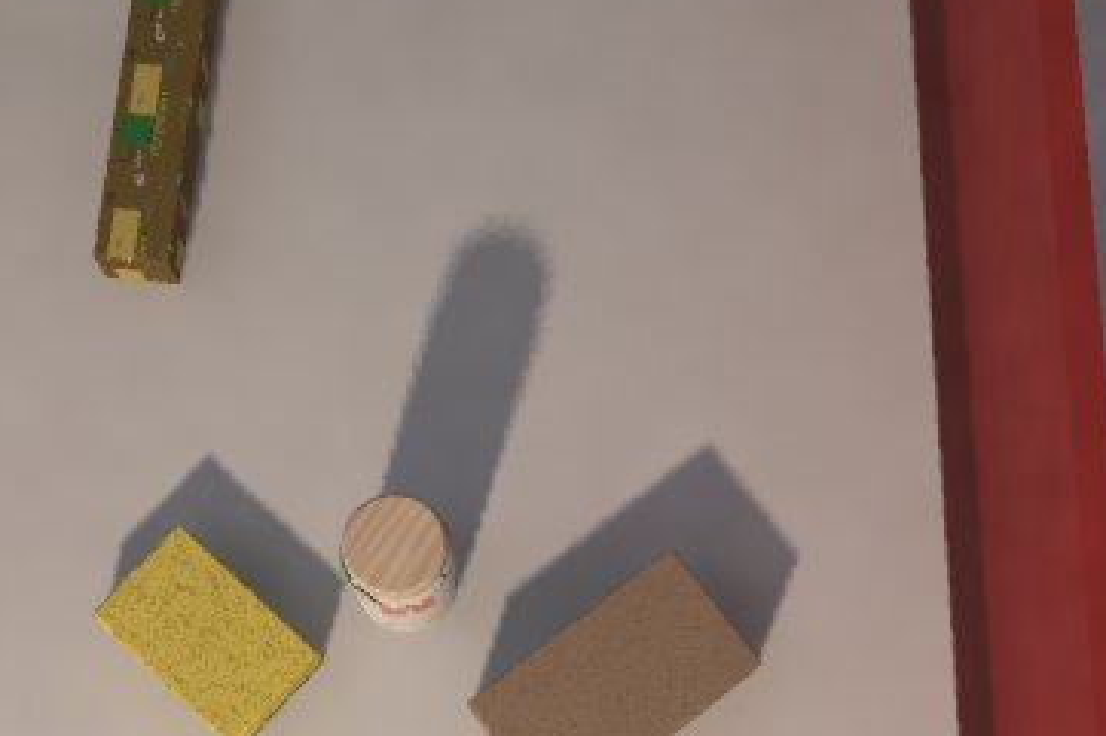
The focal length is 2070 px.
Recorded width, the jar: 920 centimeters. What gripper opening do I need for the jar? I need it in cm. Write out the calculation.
920 centimeters can't be right, so I'll go by the picture.
Distance ≈ 108.1 cm
Opposite edges: (352, 586), (450, 537)
Size in pixels = √((450 - 352)² + (586 - 537)²) = 110 px
Physical size = distance × size in pixels / focal length = 108.1 × 110 / 2070 = 5.7 cm
